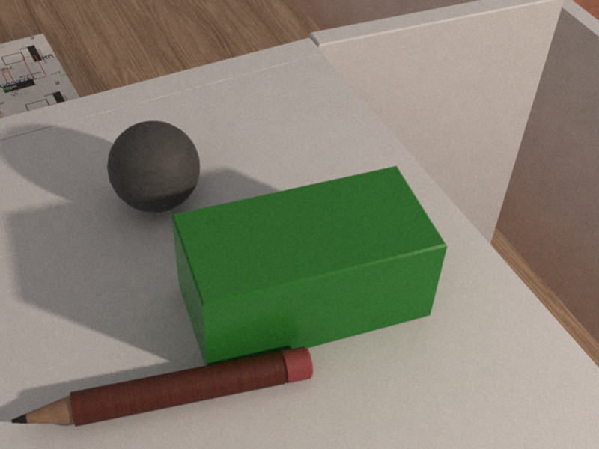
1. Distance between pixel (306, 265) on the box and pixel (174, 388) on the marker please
Just about 64 mm.
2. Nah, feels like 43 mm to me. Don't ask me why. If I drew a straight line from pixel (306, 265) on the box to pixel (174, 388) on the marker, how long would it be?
The distance is about 64 mm.
